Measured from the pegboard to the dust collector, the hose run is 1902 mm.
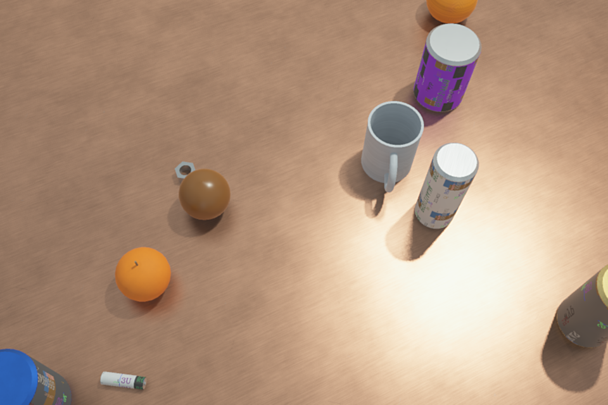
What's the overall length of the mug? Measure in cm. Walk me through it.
Distance ≈ 81.0 cm
Edges: (377, 180), (402, 102)
Apparent span = sqrt((402 - 377)^2 + (180 - 102)^2) = 82 px
Focal length ≈ 610 px
Physical span = distance * apparent span / focal length = 81.0 * 82 / 610 = 10.9 cm
